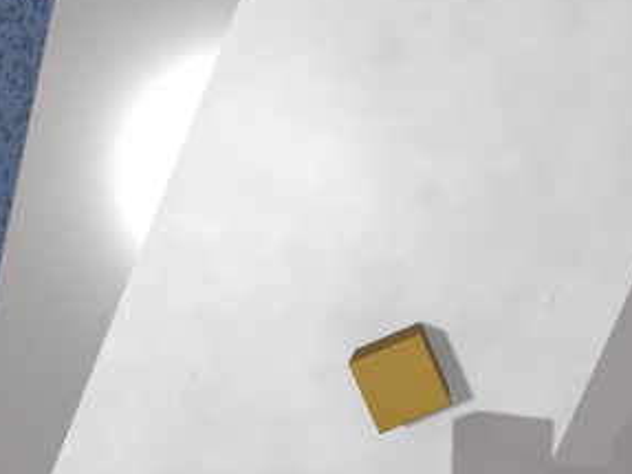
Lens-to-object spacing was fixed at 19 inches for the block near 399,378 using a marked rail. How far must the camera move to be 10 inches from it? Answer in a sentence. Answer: It works out to 9 inches.
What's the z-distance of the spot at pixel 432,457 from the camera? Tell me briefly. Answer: Depth: 20.9 inches.
